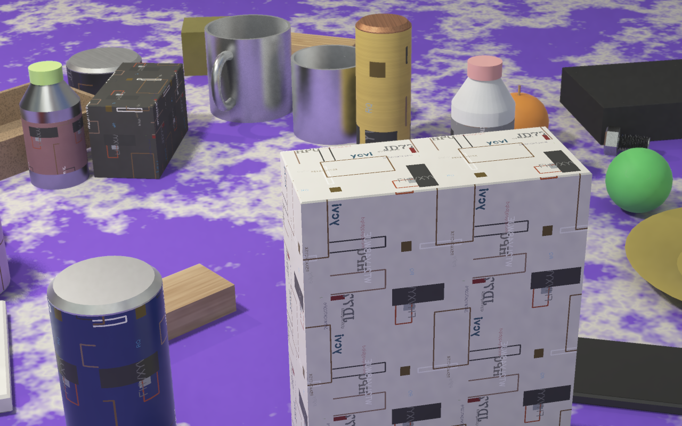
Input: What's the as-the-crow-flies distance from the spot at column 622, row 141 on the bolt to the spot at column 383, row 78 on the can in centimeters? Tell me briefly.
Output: About 24.1 cm apart.
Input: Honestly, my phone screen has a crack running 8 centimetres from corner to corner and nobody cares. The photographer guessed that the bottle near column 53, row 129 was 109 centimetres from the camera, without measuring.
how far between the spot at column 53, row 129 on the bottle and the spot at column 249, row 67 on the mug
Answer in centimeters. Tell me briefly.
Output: approx 23.1 cm
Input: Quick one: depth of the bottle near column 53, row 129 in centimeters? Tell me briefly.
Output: 104 cm from the camera.
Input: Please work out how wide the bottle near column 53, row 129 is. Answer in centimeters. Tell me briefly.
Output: Something like 5.4 cm.
